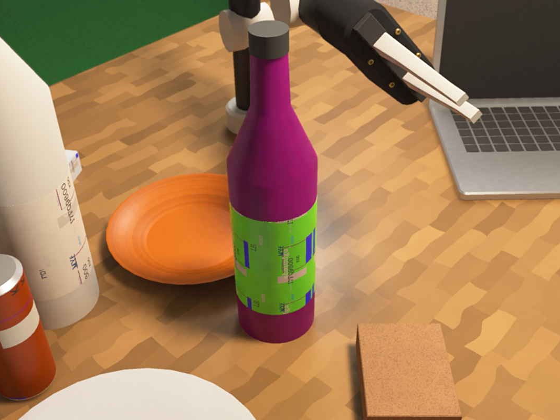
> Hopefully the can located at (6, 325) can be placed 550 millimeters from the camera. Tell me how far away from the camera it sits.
roughly 548 millimeters
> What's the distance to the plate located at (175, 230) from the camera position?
roughly 784 millimeters
